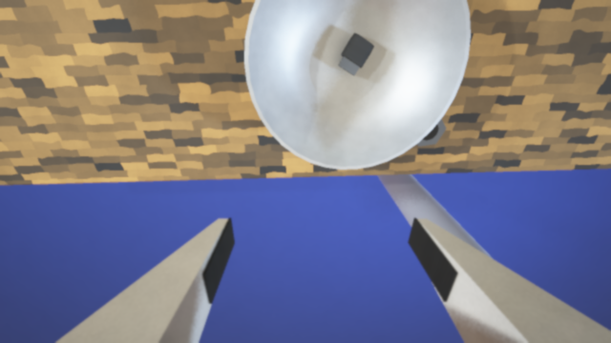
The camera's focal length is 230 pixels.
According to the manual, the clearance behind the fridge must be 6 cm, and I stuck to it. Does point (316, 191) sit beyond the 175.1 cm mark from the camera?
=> no
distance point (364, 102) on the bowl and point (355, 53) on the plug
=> 5 cm
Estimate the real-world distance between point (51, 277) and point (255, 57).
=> 236.8 cm
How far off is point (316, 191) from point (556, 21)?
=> 115.3 cm
